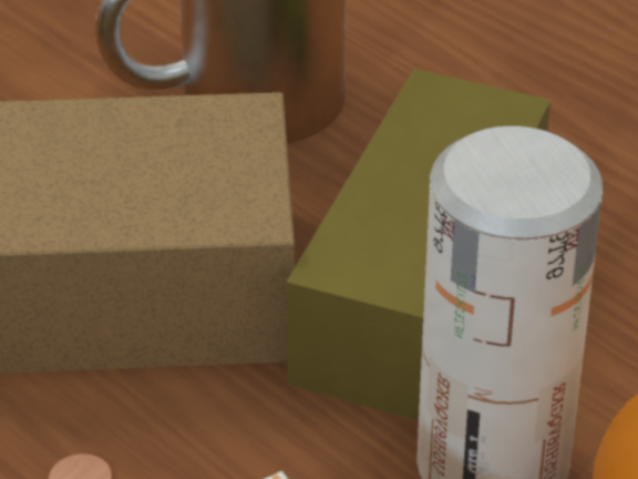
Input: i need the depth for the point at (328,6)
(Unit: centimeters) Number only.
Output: 82
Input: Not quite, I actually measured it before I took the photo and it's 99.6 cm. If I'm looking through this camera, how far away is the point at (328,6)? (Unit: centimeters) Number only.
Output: 99.6
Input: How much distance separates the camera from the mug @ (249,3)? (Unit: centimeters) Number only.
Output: 97.7
